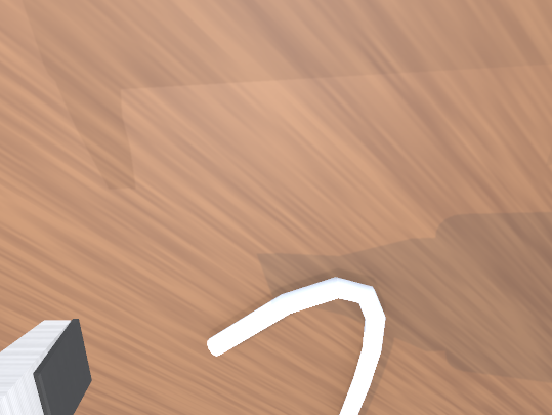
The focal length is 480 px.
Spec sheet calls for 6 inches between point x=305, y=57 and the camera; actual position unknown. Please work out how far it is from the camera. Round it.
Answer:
~4 inches.
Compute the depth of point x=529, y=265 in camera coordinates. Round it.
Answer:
~6 inches.
